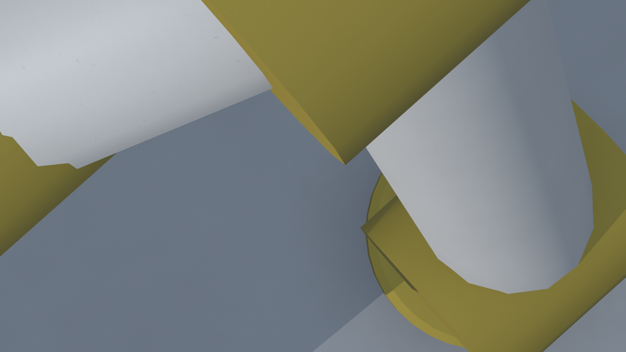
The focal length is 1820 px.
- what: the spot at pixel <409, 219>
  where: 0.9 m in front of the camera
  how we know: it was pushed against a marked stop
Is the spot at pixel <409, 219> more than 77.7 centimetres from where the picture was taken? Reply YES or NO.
YES.
